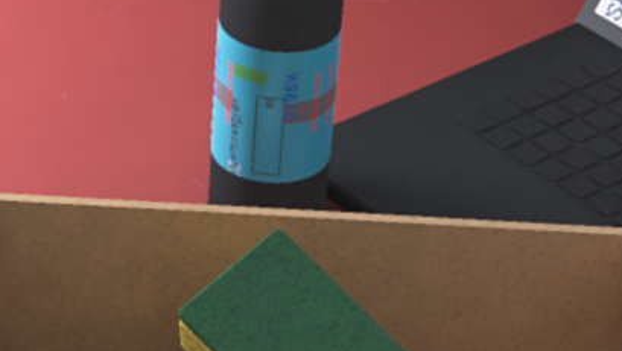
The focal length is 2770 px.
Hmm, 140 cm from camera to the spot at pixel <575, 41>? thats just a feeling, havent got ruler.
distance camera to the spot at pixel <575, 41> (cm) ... 156
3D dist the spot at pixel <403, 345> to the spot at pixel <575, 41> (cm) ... 36
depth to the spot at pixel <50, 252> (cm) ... 122
